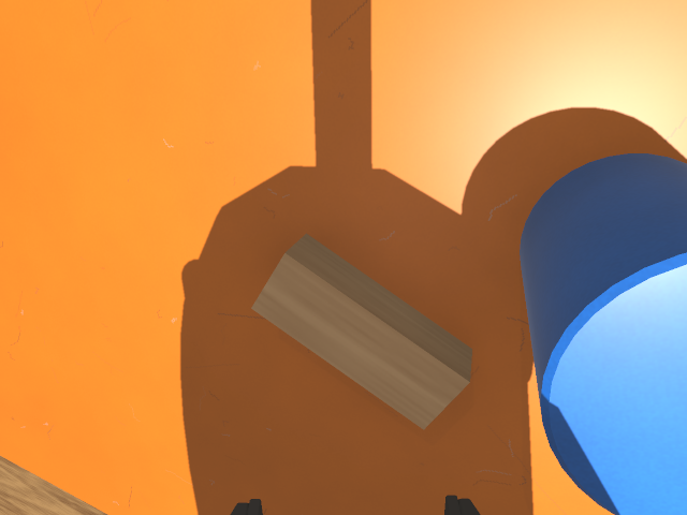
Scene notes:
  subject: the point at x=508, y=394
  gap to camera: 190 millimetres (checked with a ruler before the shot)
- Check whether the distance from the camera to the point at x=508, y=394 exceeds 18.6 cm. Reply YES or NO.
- YES
